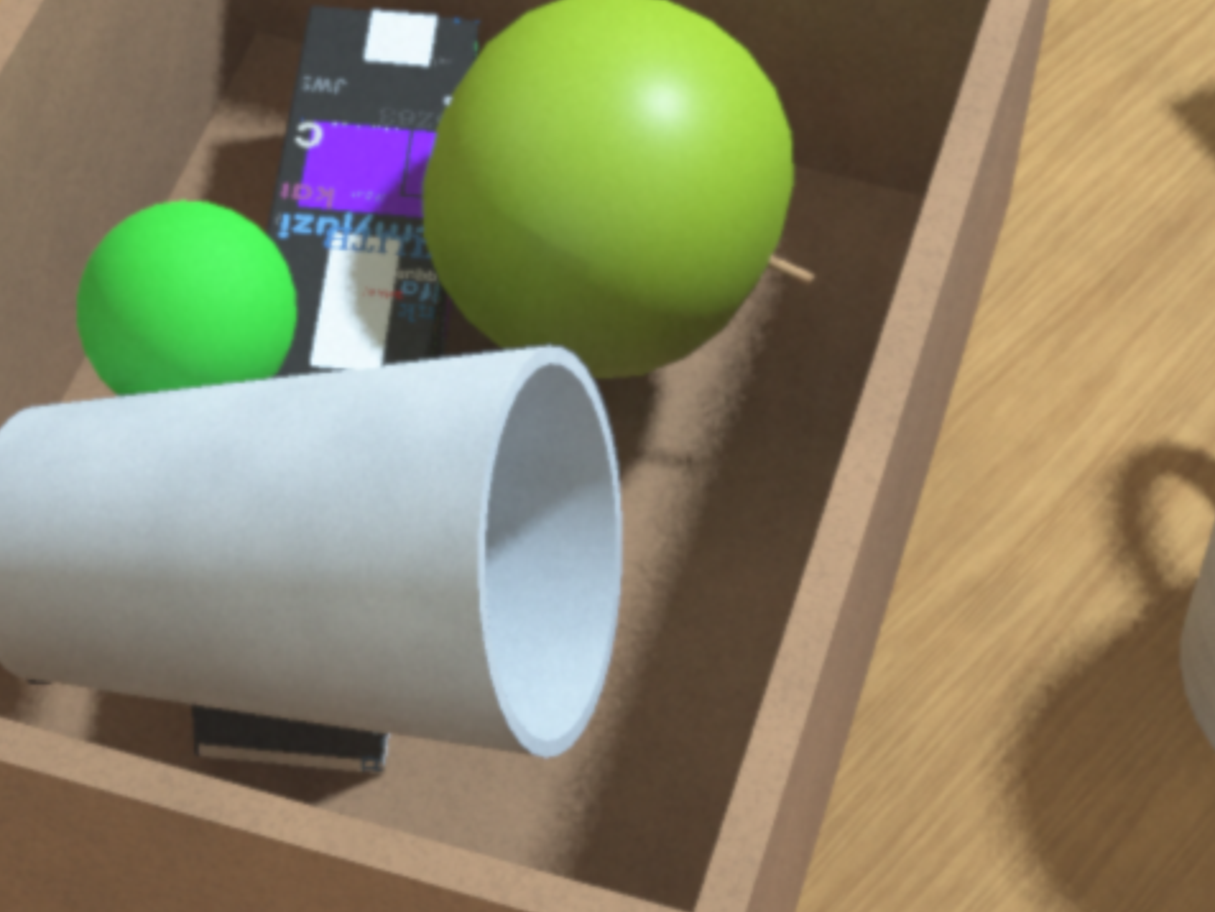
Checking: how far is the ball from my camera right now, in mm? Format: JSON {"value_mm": 666}
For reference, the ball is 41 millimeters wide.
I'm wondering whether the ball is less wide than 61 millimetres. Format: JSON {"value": true}
